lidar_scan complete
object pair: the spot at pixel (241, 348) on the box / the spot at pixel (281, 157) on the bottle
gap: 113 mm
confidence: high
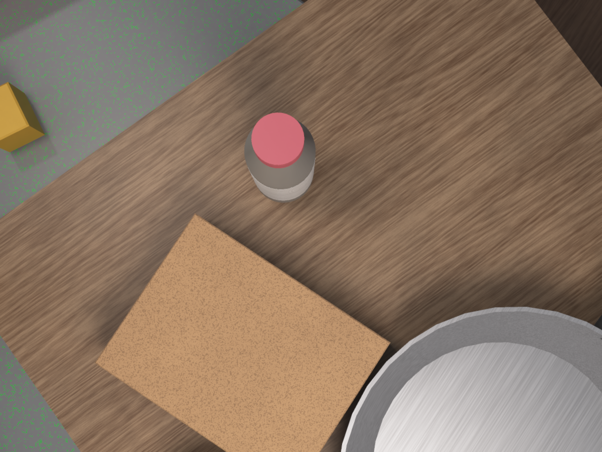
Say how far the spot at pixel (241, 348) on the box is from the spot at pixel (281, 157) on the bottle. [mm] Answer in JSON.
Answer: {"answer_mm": 113}
